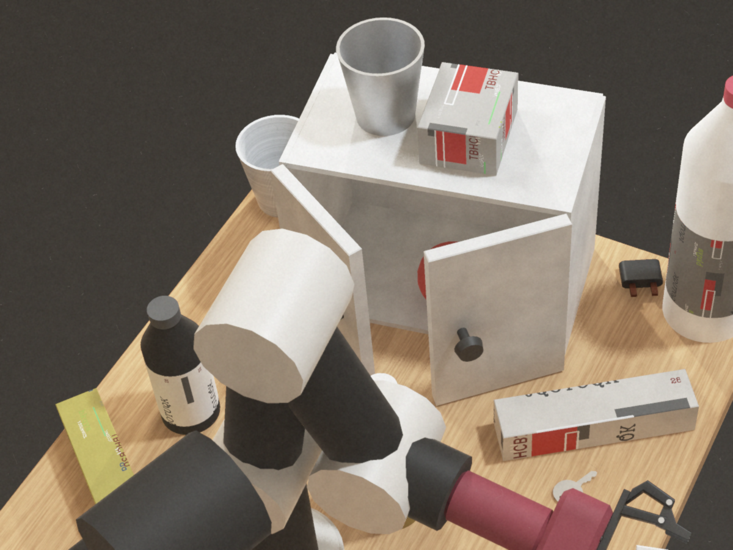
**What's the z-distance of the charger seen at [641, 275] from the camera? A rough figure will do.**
155 centimeters

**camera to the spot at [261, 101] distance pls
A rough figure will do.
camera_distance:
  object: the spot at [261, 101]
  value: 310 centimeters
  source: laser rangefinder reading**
310 centimeters

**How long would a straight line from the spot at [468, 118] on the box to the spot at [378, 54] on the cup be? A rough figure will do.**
12 centimeters

